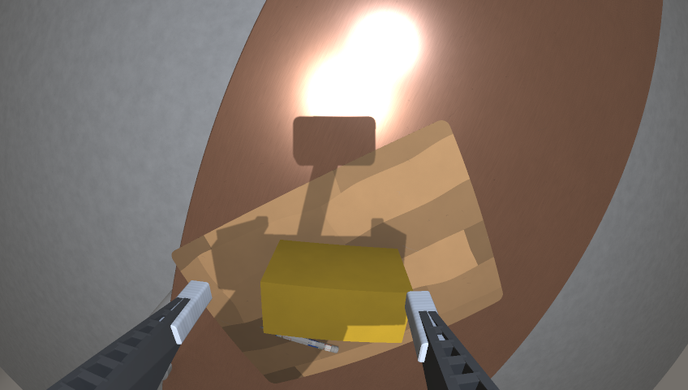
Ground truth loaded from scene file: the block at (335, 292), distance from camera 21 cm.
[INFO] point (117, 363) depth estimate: 5 cm
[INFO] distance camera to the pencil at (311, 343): 31 cm
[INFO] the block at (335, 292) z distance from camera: 21 cm
